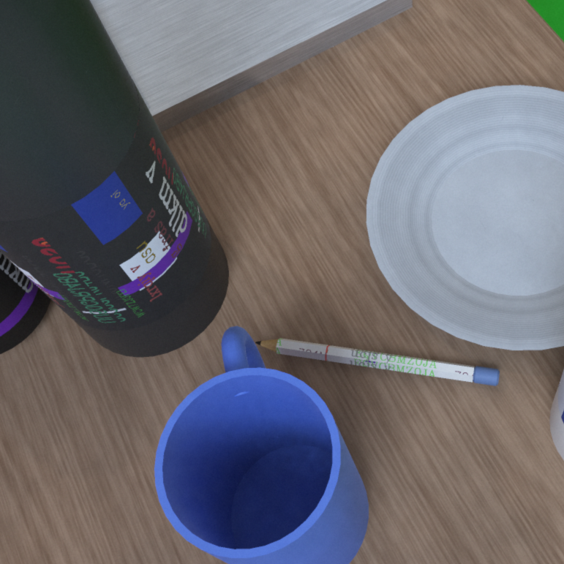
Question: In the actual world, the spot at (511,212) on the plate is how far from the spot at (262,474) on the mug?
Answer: approx 19.5 cm

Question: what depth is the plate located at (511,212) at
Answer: 47.9 cm from the camera.

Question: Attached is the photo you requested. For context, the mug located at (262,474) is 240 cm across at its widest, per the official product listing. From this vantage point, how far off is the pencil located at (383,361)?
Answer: Looks like 44.1 cm.

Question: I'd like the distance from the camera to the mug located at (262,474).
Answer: Around 42.3 cm.

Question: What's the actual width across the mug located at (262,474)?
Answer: 240 cm can't be right. It looks like about 6.7 cm.

